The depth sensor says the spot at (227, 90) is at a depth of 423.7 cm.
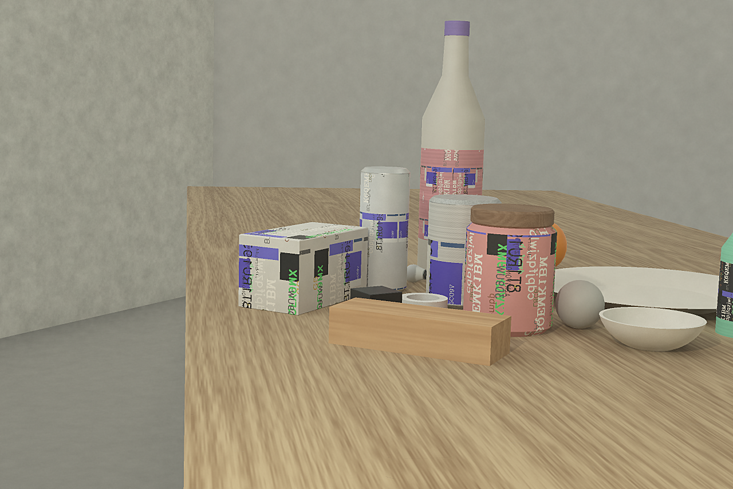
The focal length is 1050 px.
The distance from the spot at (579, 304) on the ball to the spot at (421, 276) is 24 cm.
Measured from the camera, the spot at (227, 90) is 423.7 cm away.
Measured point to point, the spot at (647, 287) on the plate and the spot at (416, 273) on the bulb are 23.5 cm apart.
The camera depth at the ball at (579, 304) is 85.3 cm.
